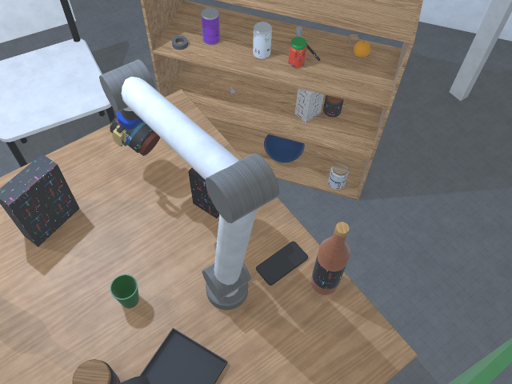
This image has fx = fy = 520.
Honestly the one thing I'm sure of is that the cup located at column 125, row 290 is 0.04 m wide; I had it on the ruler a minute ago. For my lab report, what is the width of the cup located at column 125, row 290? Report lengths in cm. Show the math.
Actual span = 4.0 cm, as given
Answer: 4.0 cm
